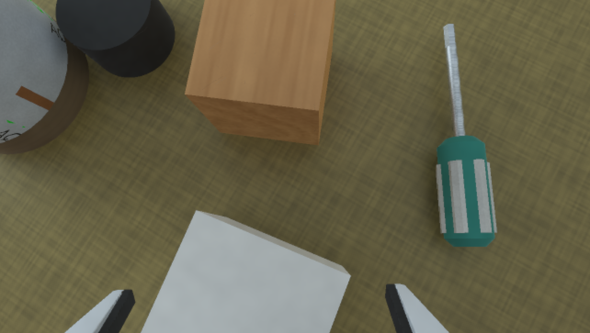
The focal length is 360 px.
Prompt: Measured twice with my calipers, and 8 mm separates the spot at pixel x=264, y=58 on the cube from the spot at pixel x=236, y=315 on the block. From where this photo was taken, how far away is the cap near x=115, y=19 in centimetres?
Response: Looks like 14.5 centimetres.

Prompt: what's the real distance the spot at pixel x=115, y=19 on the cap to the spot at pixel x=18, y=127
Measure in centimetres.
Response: 5.8 centimetres

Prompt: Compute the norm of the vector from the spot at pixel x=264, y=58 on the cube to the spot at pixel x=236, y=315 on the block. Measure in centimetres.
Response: I think there's been a mix-up: it looks like 8 centimetres, not 8 mm.

